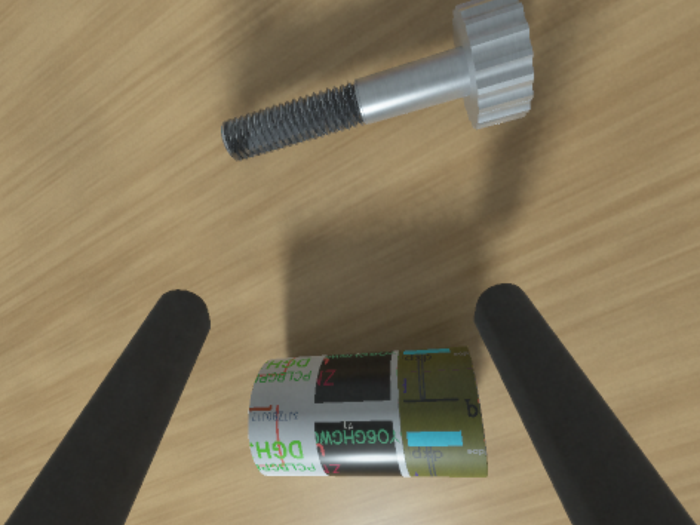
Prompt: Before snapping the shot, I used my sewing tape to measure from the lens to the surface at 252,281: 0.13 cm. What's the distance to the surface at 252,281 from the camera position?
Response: About 0.132 meters, going by the photo. Is 0.13 cm a typo?

